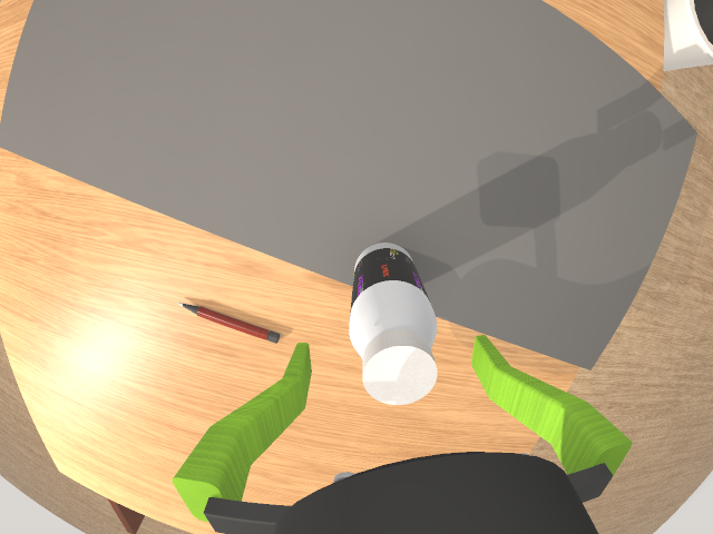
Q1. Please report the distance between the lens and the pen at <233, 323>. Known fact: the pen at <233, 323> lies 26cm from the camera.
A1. 26cm

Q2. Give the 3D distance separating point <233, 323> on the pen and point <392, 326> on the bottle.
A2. 16.4cm

